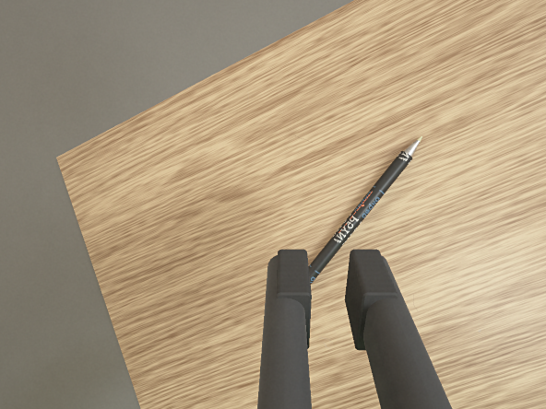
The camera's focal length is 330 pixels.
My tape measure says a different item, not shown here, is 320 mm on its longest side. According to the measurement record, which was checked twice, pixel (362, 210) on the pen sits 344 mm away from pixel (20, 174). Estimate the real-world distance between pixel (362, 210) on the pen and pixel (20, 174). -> 344 mm.
